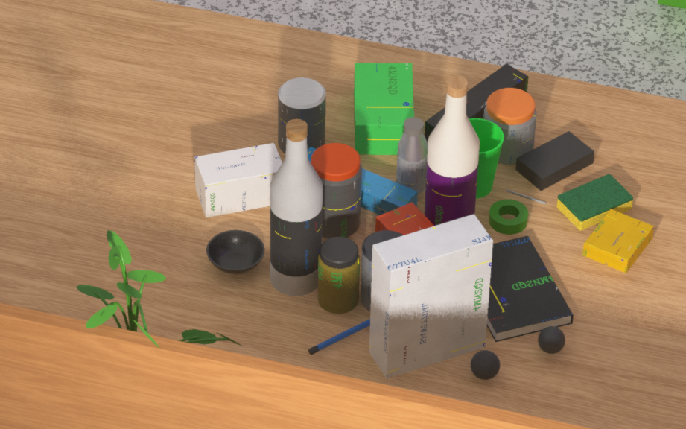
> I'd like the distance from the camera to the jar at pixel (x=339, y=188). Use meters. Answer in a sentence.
The distance from the camera to the jar at pixel (x=339, y=188) is 4.08 m.
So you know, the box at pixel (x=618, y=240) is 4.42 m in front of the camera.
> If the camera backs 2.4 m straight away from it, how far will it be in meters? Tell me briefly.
That would be 6.82 m.
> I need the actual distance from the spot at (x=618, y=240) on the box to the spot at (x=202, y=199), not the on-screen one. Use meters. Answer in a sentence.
The straight-line distance between the spot at (x=618, y=240) on the box and the spot at (x=202, y=199) is 0.68 m.
